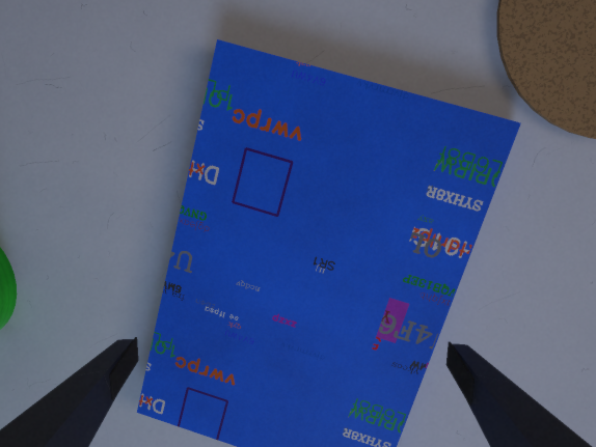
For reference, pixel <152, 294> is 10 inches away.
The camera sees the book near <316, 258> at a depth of 8.7 inches.
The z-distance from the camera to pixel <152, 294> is 10 inches.
